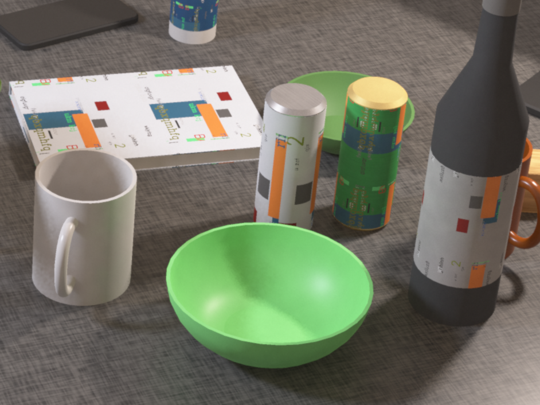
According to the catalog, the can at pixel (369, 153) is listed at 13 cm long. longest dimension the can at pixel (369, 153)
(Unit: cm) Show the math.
Real size = 13.0 cm (your figure)
No estimate is needed, so the answer is 13.0 cm.
